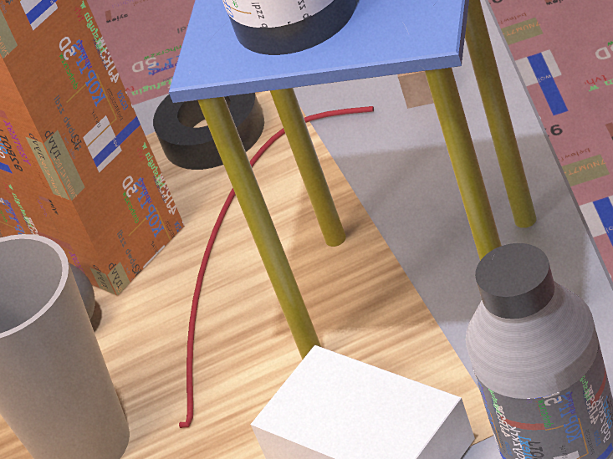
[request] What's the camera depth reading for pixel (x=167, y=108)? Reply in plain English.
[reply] It's roughly 104.3 centimetres from the lens.
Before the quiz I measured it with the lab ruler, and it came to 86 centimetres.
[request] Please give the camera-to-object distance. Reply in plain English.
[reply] It's 86 centimetres away.
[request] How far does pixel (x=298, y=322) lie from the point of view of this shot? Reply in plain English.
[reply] 71.5 centimetres.
